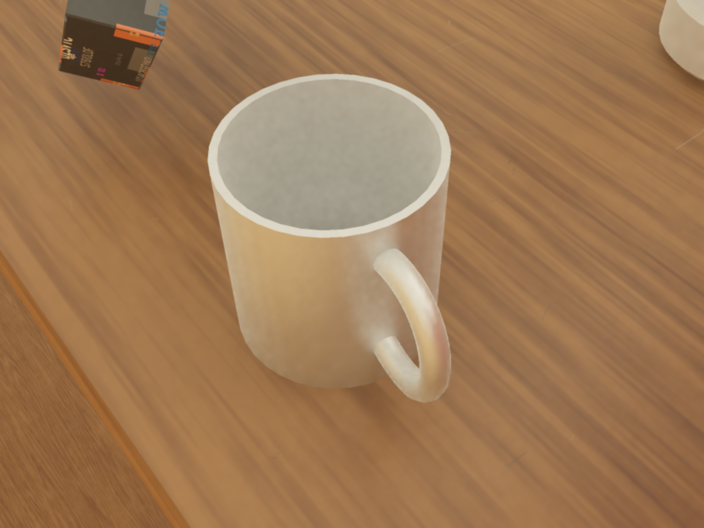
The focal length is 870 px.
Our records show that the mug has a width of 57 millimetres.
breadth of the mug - 57 millimetres.
